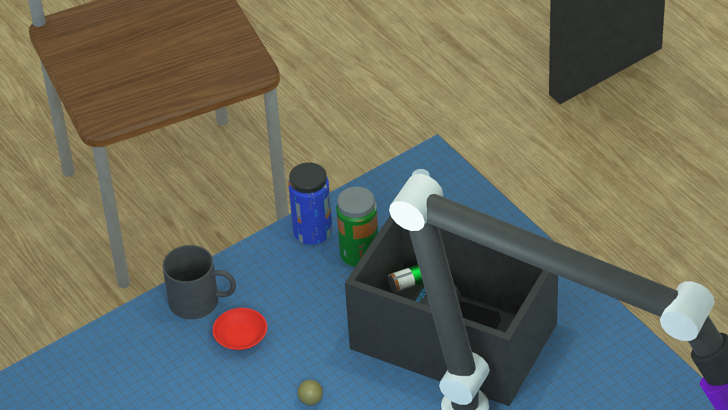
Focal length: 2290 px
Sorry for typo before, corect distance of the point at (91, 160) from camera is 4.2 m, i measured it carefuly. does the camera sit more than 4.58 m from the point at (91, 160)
no
